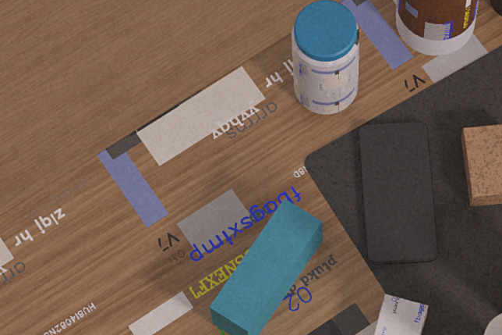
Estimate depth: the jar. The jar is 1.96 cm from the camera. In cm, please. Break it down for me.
1.96 cm can't be right, so I'll go by the picture.
Actual size ≈ 6.7 cm
Endpoints: (292, 57), (358, 57)
Apparent size = 358 − 292 = 66 px
Focal length ≈ 1900 px
Depth = focal length × actual size / apparent size = 1900 × 6.7 / 66 = 192.9 cm
